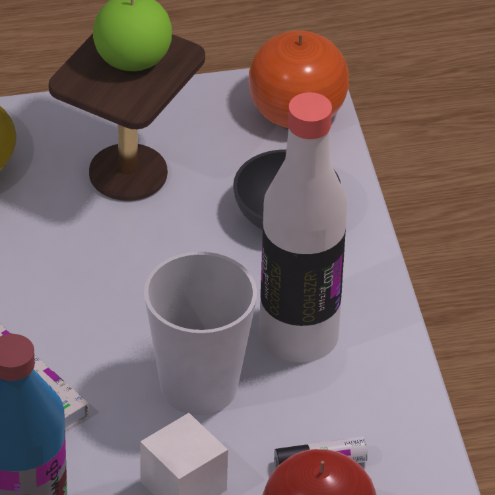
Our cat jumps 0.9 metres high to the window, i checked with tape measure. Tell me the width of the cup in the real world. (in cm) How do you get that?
Distance ~ 208.6 cm
Opposite edges: (153, 341), (251, 323)
Apparent size = sqrt((251 - 153)**2 + (341 - 323)**2) = 100 px
Focal length ~ 2910 px
True size = distance * apparent size / focal length = 208.6 * 100 / 2910 = 7.2 cm
